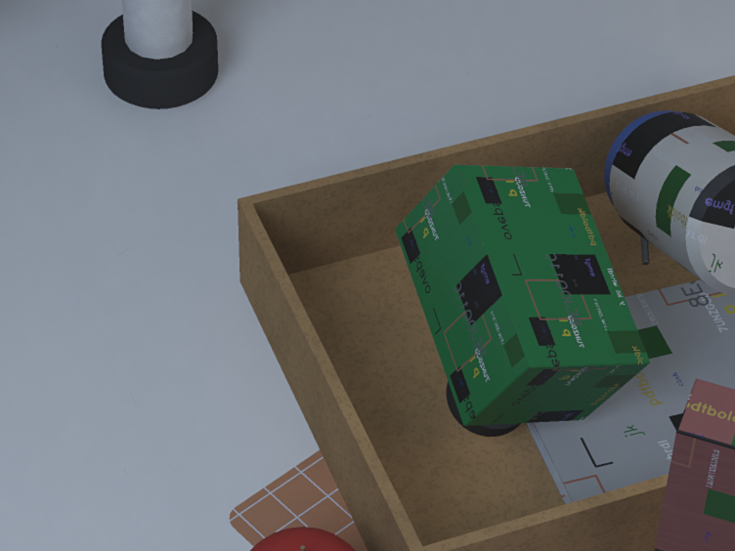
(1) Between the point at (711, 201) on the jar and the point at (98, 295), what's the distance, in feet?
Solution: About 1.3 ft
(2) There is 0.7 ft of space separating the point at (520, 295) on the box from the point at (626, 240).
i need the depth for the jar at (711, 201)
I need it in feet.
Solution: About 4.1 ft
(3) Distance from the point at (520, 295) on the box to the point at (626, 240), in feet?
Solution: 0.7 ft
